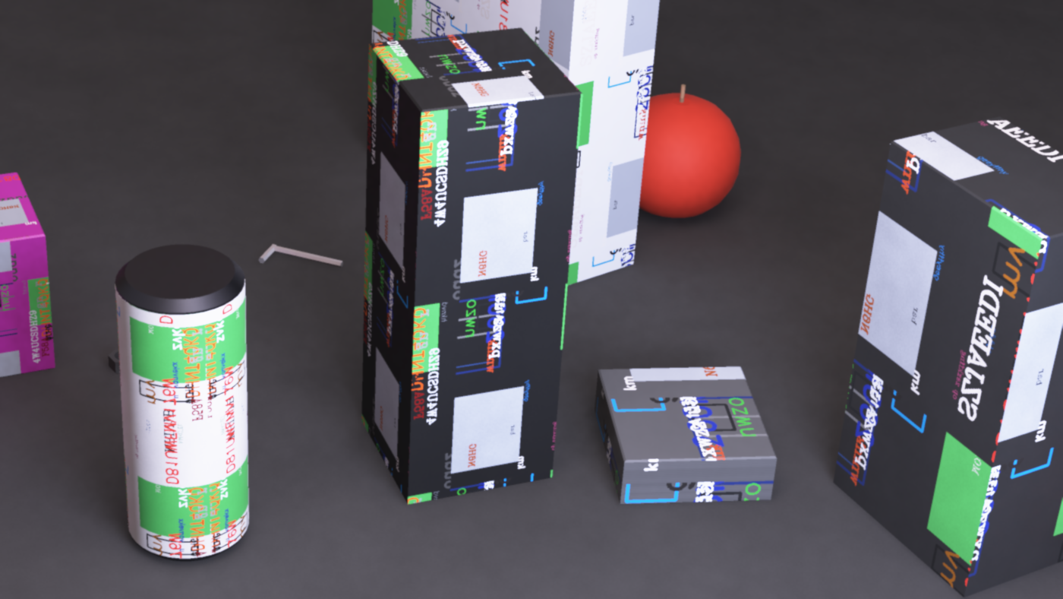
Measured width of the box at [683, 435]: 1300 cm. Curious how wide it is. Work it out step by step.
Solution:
1300 cm can't be right, so I'll go by the picture.
Depth ≈ 95.2 cm
Edge pixels: (602, 437), (766, 432)
Size in the image = √((766 − 602)² + (437 − 432)²) = 164 px
Focal length ≈ 2010 px
True size = depth × size in the image / focal length = 95.2 × 164 / 2010 = 7.8 cm
